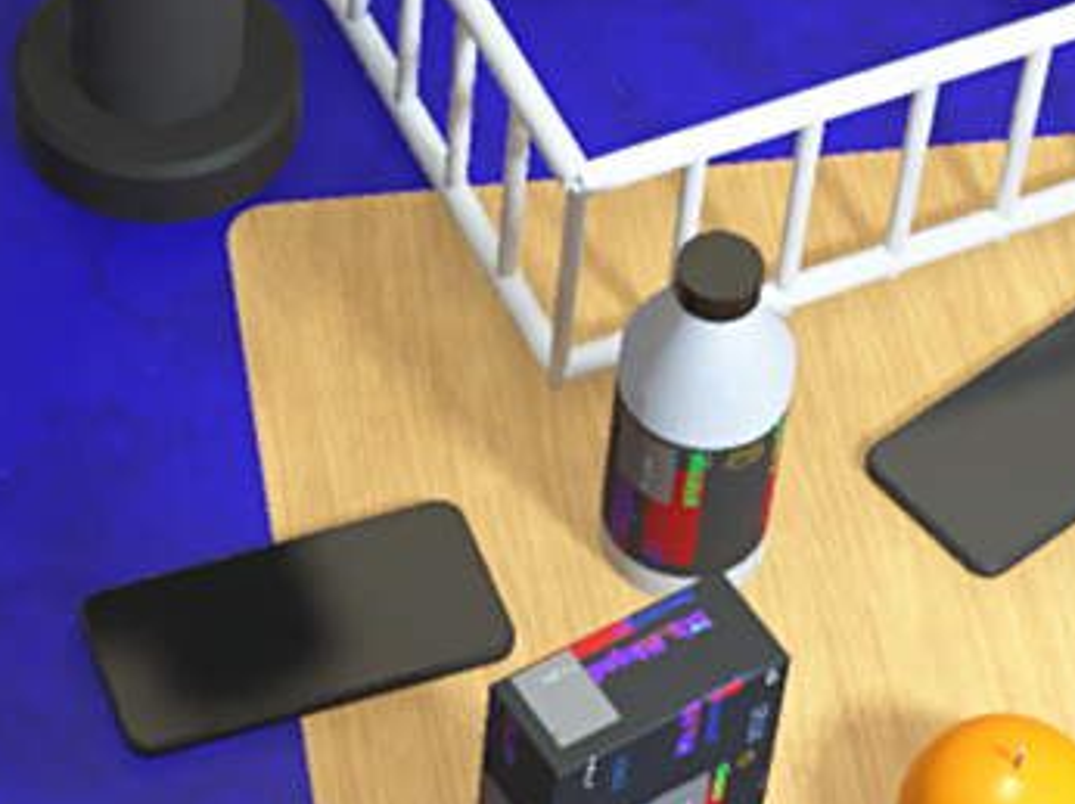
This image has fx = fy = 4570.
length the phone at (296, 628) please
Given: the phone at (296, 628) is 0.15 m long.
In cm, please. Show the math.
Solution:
Physical span = 15.0 cm (as stated)
No estimate is needed, so the answer is 15.0 cm.
